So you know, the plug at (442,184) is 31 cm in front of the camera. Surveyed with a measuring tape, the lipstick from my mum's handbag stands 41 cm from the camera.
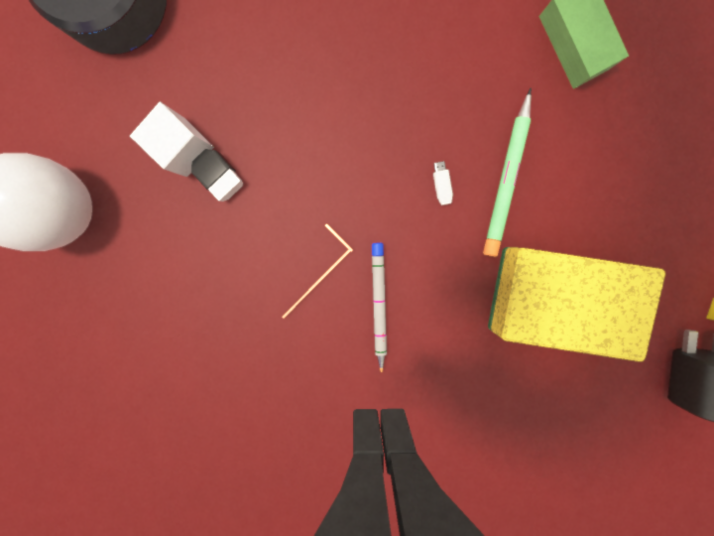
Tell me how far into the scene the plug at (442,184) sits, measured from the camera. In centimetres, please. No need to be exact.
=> 31 cm.
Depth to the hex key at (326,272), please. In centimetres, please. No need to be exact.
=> 32 cm.
